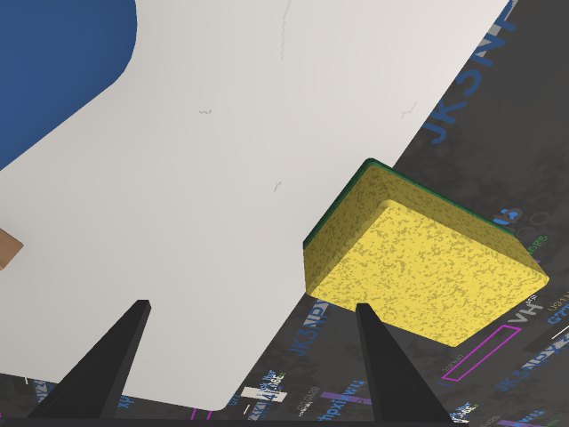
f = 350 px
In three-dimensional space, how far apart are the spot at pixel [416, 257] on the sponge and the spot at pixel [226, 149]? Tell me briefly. About 93mm.
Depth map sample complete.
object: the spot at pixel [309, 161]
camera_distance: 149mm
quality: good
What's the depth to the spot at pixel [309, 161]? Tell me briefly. The stated value is 149mm.
